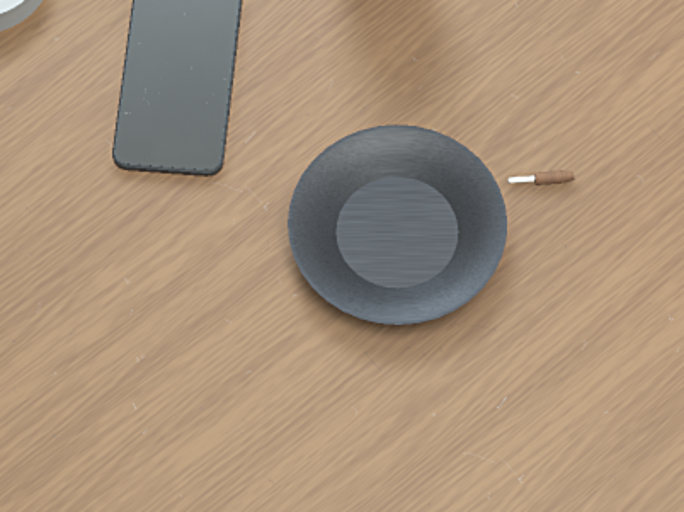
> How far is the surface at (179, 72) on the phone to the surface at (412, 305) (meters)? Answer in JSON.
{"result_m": 0.24}
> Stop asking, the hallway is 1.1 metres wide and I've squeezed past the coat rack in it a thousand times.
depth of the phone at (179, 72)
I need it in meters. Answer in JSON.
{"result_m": 1.98}
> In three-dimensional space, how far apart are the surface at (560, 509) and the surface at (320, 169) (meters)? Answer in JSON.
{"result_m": 0.28}
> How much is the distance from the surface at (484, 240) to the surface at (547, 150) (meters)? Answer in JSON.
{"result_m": 0.09}
